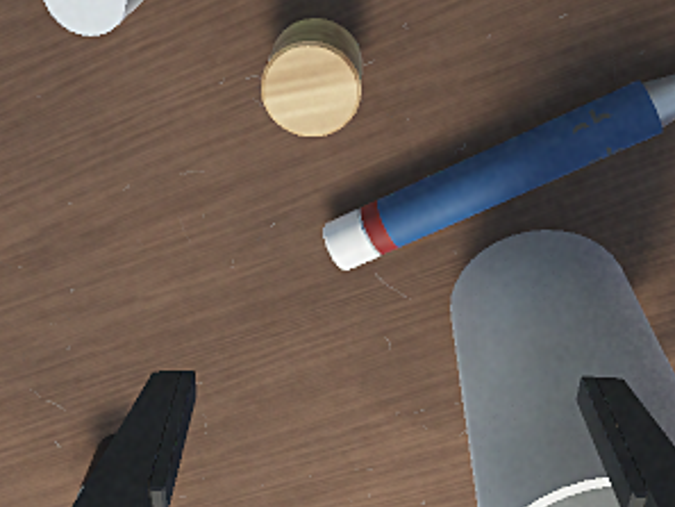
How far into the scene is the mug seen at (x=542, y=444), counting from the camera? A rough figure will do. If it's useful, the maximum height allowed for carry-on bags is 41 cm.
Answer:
Around 19 cm
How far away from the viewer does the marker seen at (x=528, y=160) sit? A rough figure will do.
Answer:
Around 23 cm
